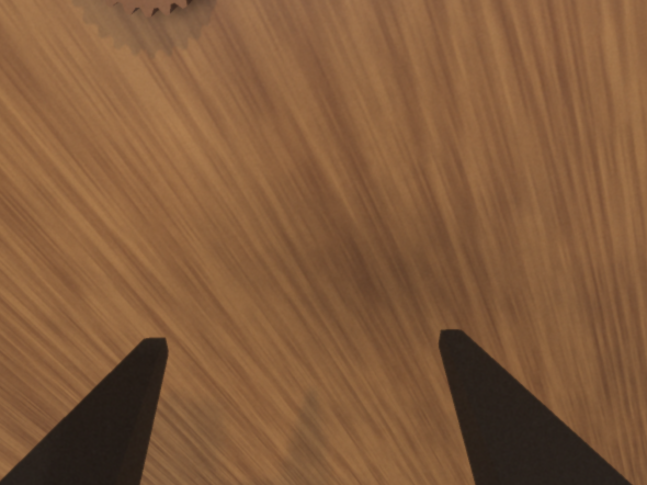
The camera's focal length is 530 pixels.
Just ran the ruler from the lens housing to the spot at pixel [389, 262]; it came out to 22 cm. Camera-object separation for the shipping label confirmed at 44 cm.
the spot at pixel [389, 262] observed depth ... 22 cm
